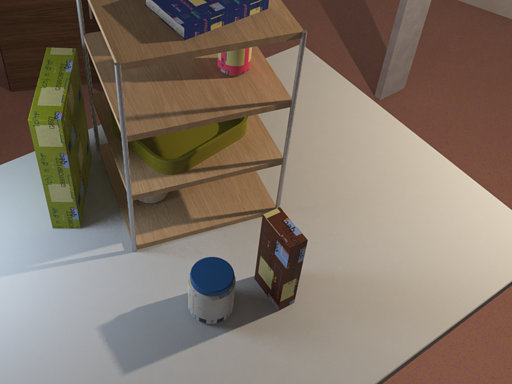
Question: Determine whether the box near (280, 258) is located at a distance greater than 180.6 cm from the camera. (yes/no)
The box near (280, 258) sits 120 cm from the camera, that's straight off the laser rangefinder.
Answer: no

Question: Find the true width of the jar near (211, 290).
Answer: ~8.3 cm

